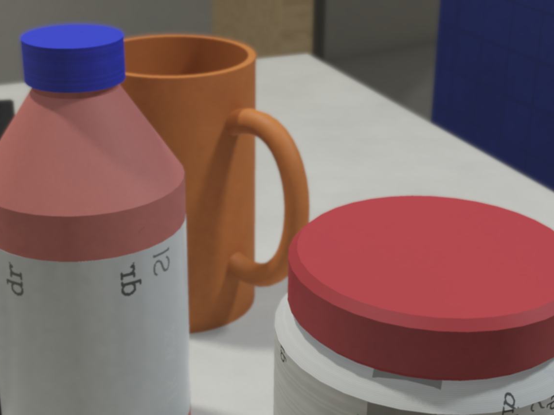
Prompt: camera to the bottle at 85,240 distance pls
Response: 291 mm

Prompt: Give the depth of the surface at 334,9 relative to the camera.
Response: 4001 mm

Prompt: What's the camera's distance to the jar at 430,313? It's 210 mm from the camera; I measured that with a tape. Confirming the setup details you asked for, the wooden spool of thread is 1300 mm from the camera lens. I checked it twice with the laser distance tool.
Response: 210 mm

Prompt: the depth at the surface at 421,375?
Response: 213 mm

